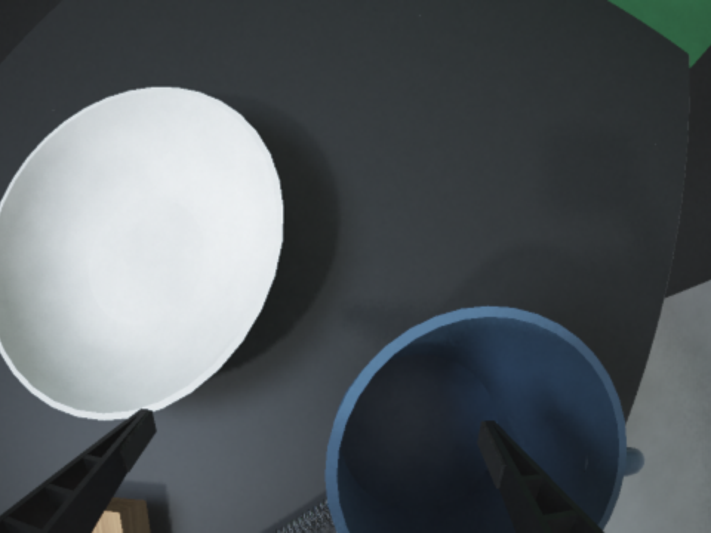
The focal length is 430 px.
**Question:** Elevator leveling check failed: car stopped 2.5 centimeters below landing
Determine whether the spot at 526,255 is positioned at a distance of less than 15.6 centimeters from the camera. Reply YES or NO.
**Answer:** NO.

